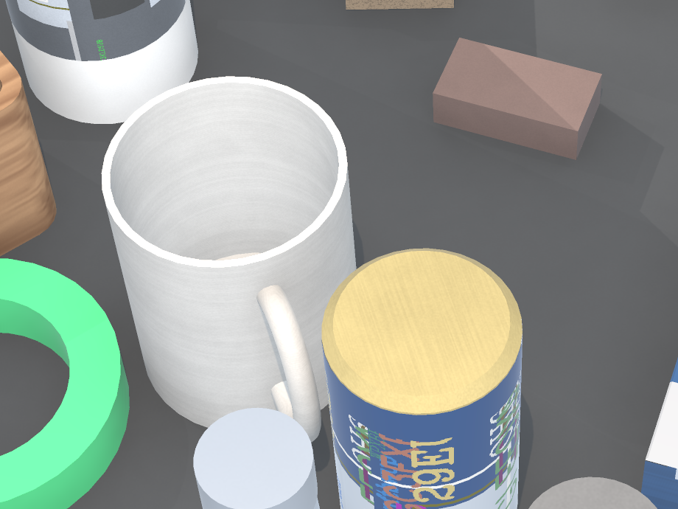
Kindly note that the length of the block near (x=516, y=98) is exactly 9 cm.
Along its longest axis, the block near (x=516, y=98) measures 9 cm.
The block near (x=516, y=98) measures 5 cm across.
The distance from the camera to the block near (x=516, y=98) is 115 cm.
